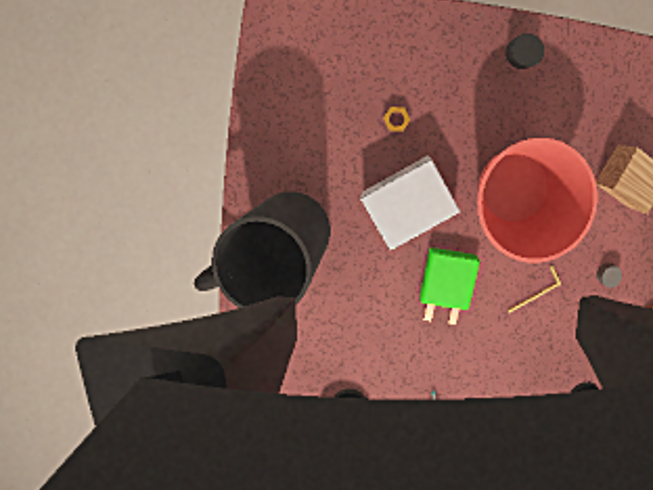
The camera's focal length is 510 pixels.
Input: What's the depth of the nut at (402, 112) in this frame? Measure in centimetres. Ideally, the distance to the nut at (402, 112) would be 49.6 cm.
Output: 39.8 cm
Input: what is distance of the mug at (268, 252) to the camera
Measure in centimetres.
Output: 44.7 cm
